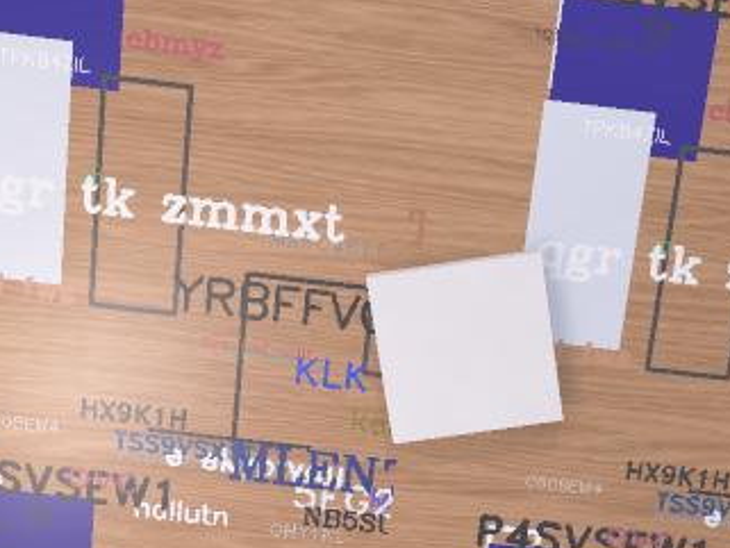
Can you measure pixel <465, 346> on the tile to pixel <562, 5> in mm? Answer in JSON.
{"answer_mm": 150}
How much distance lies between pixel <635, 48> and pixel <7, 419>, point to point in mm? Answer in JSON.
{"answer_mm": 320}
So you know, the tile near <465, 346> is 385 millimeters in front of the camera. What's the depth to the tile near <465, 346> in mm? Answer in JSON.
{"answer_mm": 385}
